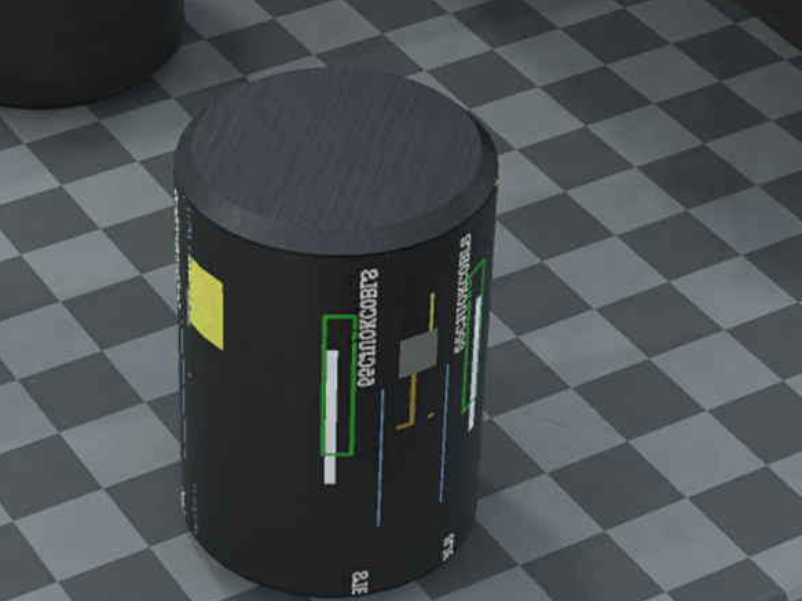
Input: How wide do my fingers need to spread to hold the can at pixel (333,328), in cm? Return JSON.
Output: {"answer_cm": 7.2}
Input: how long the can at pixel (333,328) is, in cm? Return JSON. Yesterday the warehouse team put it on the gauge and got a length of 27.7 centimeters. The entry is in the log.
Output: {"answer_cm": 27.7}
